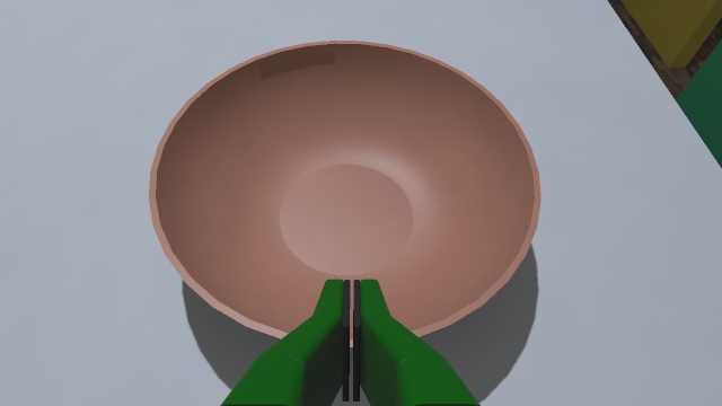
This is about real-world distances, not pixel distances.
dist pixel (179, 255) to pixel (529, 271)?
178 mm

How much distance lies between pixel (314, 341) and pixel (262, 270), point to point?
158 mm

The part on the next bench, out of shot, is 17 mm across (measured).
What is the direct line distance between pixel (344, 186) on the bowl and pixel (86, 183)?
152 mm

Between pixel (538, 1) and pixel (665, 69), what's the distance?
1692 mm

